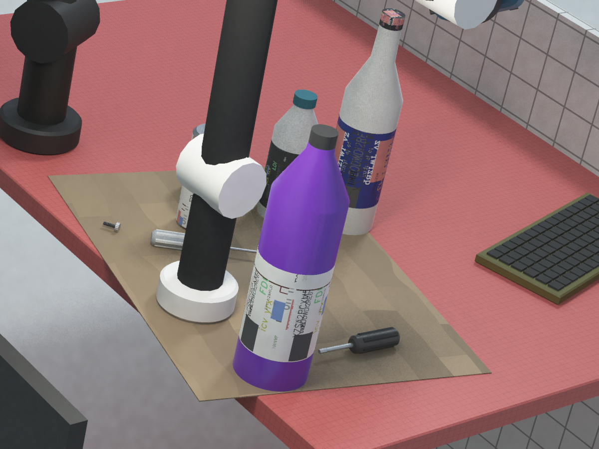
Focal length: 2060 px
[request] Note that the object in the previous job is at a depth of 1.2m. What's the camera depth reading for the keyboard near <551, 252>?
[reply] Around 2.72m.
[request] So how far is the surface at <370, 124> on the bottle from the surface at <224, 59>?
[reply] approx 0.38m
